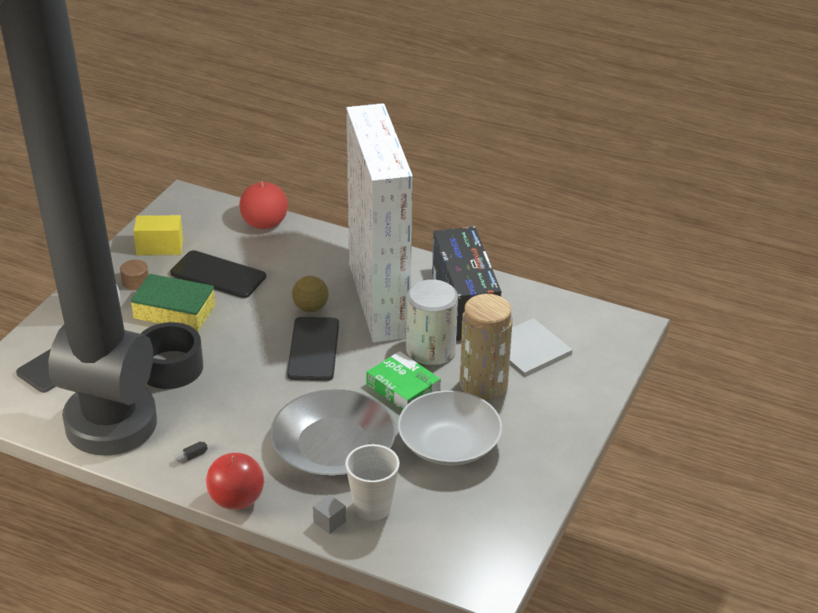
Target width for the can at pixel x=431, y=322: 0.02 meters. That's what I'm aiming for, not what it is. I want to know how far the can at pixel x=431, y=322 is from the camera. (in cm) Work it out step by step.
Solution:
Actual size ≈ 7.2 cm
Opposite edges: (407, 322), (456, 322)
Apparent size = 456 − 407 = 49 px
Focal length ≈ 1440 px
Distance from the camera = focal length × actual size / apparent size = 1440 × 7.2 / 49 = 211.6 cm
